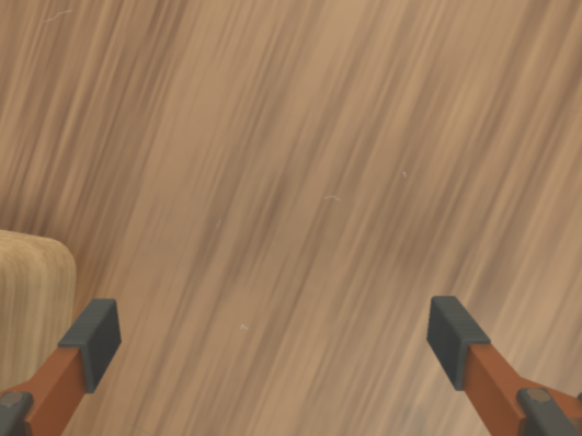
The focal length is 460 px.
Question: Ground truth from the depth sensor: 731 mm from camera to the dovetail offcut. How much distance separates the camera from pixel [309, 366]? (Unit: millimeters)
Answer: 209 mm.

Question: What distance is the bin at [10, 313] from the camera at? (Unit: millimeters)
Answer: 186 mm.

